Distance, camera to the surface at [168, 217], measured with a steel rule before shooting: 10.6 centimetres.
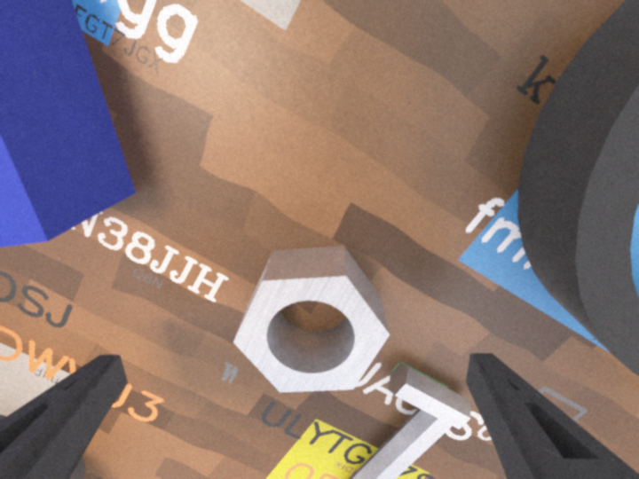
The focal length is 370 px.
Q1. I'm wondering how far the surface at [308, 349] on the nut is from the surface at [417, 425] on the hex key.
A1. I get 4.8 centimetres.

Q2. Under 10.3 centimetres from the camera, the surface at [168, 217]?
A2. no

